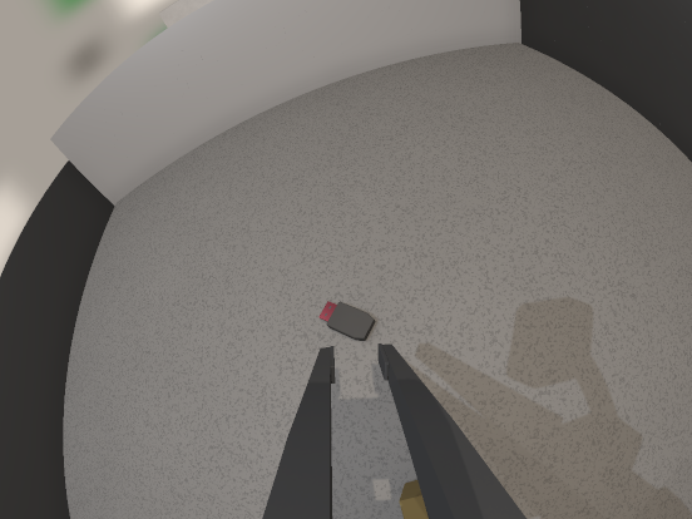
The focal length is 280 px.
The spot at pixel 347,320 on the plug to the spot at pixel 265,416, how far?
94 millimeters
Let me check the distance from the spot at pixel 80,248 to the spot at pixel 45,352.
226 millimeters
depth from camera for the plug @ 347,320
188 millimeters
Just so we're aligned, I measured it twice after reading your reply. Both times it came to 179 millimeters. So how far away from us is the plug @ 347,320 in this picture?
179 millimeters
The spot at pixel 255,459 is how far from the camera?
148 millimeters
